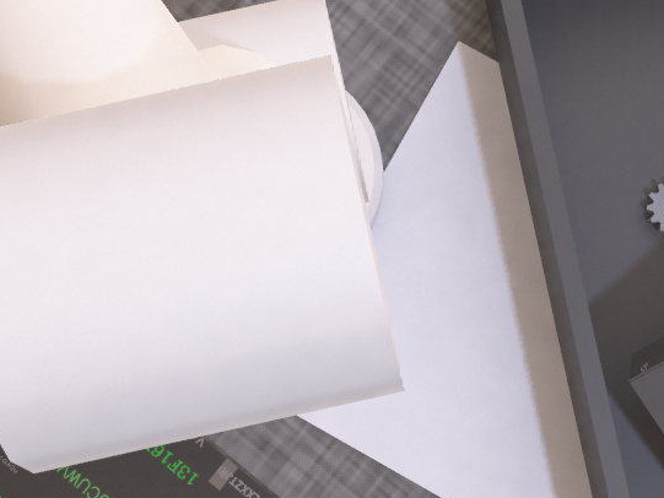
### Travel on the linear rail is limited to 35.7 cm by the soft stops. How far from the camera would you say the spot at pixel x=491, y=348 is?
Approx. 75 cm.

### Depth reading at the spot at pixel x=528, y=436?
Approx. 74.5 cm.

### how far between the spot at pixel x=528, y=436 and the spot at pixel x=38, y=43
Approx. 42 cm.

